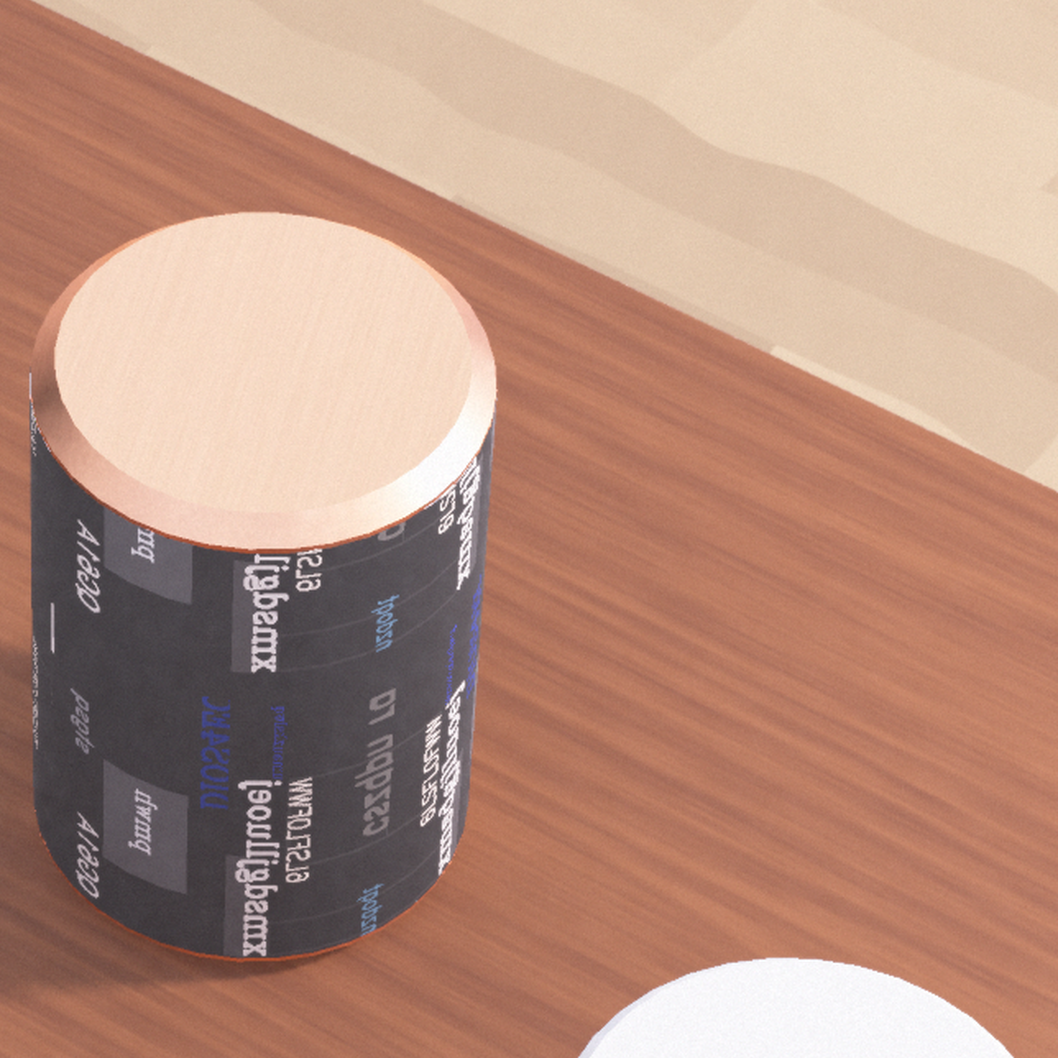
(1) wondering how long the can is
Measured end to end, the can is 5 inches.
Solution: Along its longest axis, the can measures 5 inches.
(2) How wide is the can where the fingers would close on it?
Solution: The can measures 2.9 inches across.
